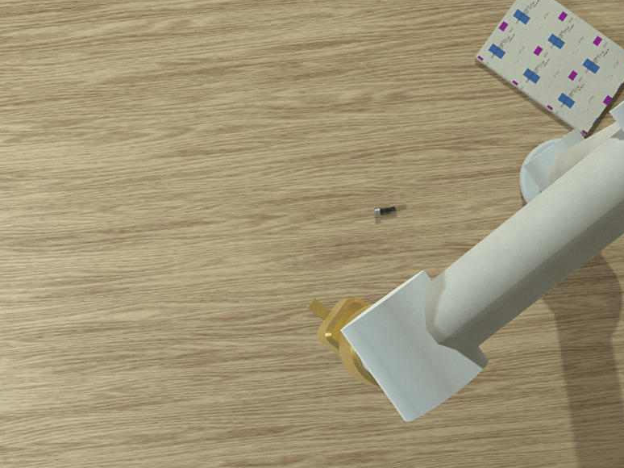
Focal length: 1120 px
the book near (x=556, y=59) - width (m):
0.12
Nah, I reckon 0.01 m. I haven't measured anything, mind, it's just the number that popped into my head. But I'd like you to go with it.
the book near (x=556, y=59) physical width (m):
0.12
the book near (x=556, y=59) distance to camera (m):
1.46
